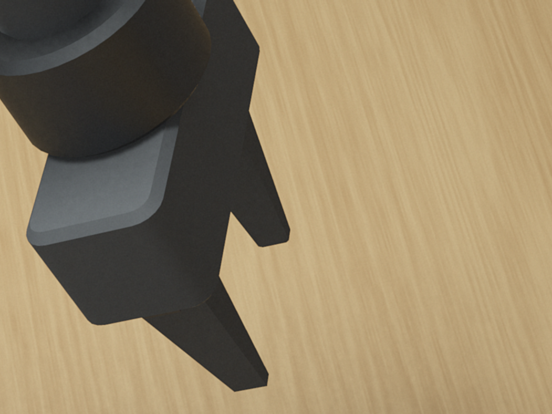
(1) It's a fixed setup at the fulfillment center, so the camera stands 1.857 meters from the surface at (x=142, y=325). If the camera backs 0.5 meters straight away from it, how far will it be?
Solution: That would be 2.357 meters.
